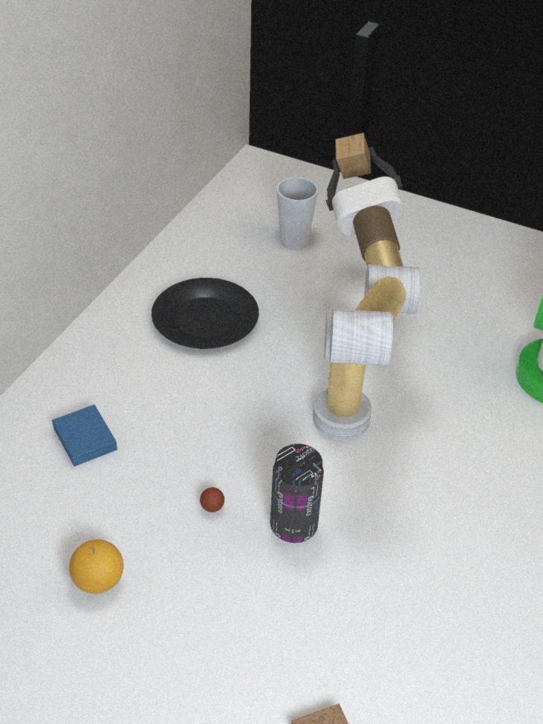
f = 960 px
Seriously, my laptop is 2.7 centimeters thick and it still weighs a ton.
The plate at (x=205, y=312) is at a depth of 157.6 centimeters.
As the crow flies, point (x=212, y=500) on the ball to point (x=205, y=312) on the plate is 40.5 centimeters.
